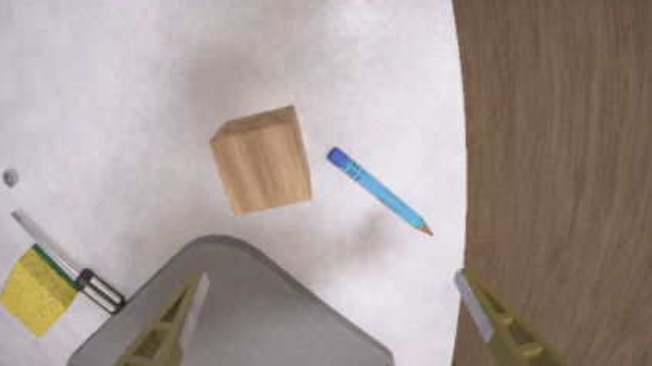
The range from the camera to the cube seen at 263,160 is 14.5 cm.
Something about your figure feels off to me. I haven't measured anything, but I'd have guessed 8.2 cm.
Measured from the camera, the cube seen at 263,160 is 14.5 cm away.
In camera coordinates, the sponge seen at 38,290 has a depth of 18.2 cm.
